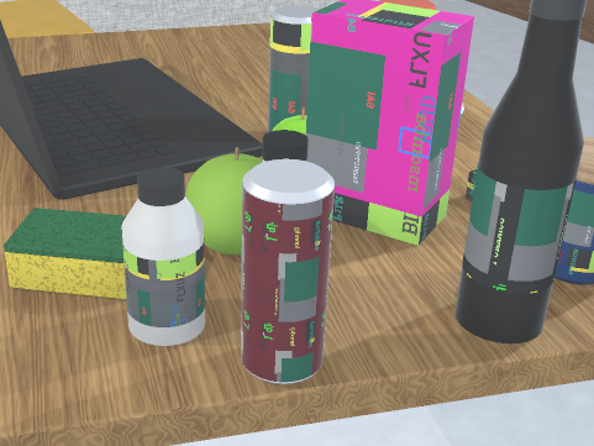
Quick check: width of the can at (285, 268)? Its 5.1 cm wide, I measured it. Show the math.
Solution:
Actual size ≈ 5.1 cm (as stated)
So the width is 5.1 cm.
